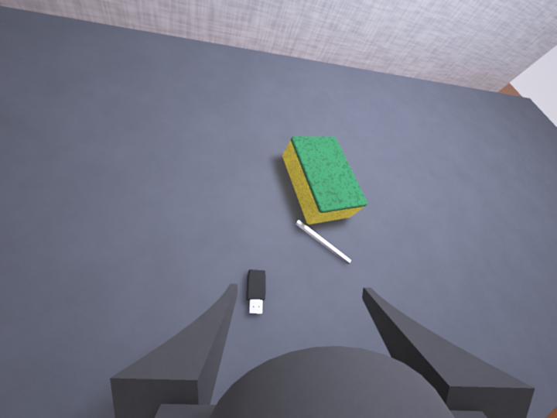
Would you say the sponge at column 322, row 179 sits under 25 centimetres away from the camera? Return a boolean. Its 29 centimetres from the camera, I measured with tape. false
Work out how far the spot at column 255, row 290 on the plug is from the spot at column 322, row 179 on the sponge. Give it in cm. 15 centimetres
